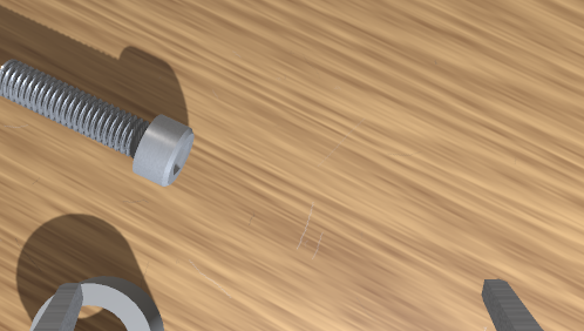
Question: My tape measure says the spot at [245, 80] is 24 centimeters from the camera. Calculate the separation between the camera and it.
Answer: 24 centimeters

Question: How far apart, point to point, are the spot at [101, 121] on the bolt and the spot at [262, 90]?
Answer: About 6 centimeters

